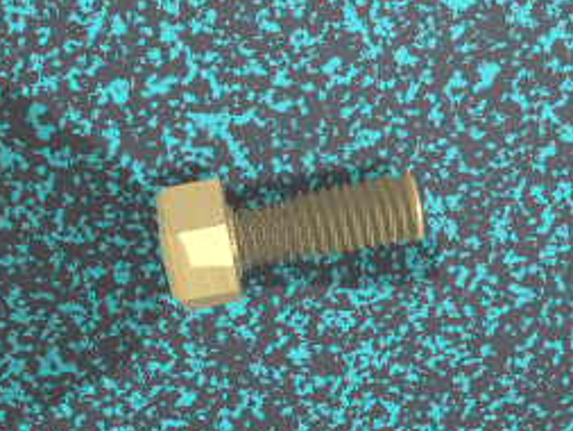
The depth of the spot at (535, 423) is 21.3 centimeters.
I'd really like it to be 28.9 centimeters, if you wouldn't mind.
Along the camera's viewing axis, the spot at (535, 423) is 21.3 centimeters out.
